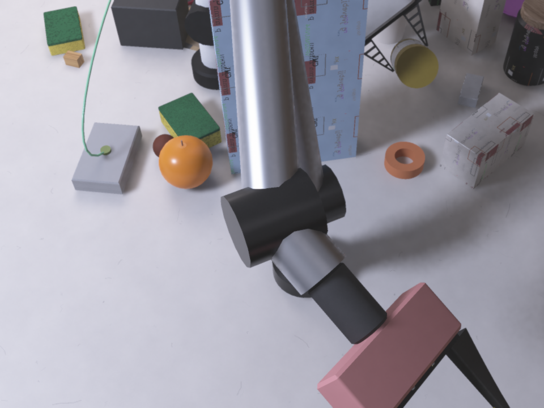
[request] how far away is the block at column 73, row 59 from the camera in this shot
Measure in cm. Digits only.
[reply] 129
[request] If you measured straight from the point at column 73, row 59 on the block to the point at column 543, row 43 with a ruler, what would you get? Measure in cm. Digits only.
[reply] 79
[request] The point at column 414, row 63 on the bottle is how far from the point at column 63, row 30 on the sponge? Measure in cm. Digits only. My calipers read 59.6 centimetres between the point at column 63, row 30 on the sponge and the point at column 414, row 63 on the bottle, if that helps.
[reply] 59.6
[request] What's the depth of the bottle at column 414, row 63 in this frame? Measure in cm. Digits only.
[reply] 95.7
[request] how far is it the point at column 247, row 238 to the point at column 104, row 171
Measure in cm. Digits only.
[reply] 49.5
